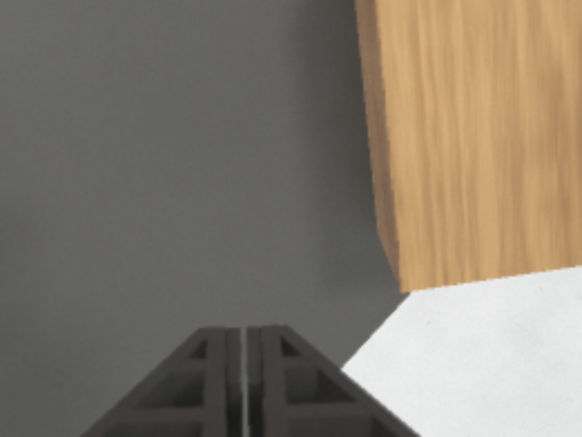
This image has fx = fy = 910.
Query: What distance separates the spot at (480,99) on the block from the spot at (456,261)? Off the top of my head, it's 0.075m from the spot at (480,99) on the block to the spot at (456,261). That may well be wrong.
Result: About 0.042m.
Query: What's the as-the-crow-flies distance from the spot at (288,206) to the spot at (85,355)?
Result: About 0.074m.
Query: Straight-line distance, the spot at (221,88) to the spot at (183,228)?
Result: About 0.042m.
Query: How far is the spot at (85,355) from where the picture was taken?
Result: About 0.264m.
